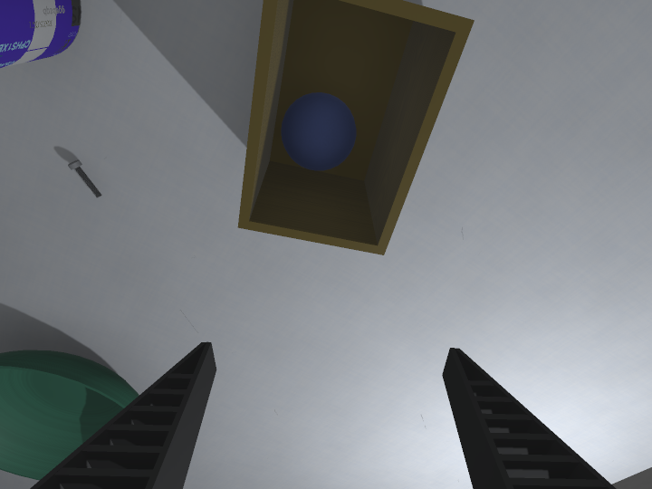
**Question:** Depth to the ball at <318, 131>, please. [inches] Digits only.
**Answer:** 7.6

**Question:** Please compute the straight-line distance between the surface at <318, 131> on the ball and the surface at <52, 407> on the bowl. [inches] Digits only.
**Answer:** 16.5

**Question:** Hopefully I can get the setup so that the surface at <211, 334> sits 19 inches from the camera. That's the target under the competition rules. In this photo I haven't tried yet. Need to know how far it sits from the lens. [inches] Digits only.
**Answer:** 13.4

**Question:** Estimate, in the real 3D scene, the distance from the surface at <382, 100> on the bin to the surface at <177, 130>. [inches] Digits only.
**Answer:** 5.1

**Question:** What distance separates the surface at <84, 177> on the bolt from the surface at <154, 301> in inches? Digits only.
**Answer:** 4.6

